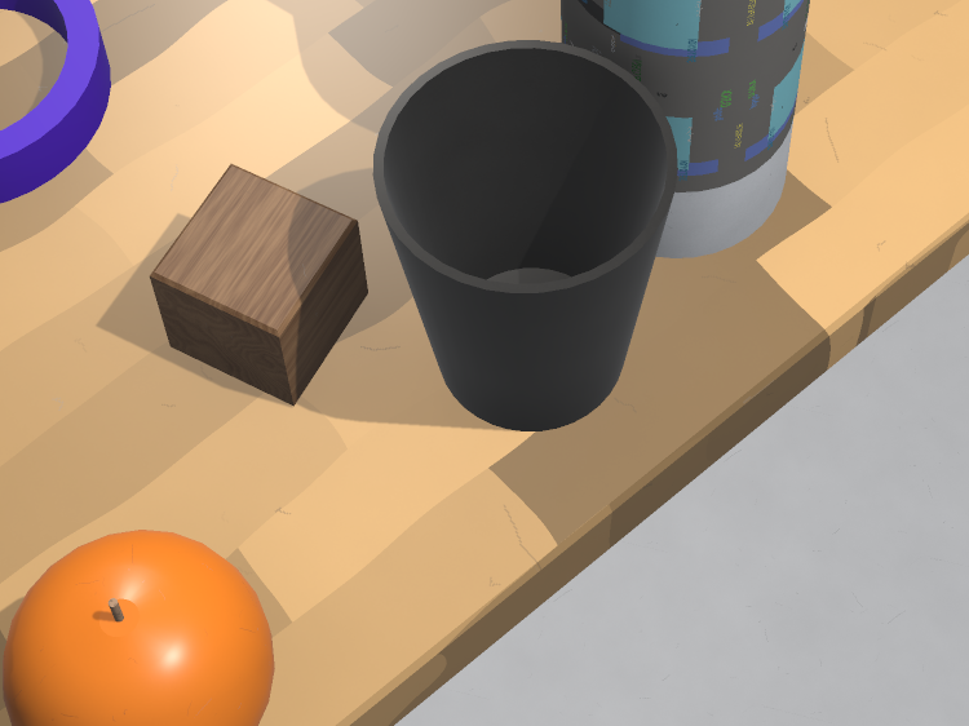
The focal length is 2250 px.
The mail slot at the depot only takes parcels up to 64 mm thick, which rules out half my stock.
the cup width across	81 mm
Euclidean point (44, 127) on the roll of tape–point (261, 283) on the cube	112 mm
